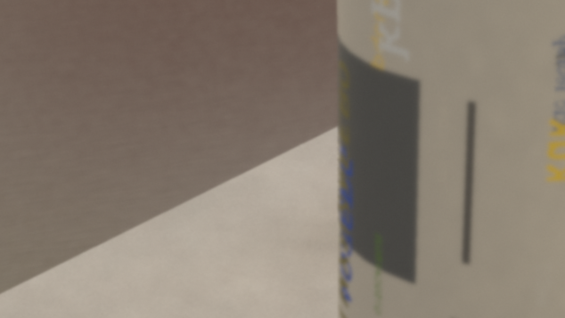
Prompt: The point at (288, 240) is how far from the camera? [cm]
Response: 39.4 cm

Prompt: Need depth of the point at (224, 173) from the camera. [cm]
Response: 180.5 cm

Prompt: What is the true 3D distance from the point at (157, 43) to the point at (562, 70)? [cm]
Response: 207.7 cm

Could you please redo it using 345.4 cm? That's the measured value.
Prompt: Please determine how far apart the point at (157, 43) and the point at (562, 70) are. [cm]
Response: 345.4 cm

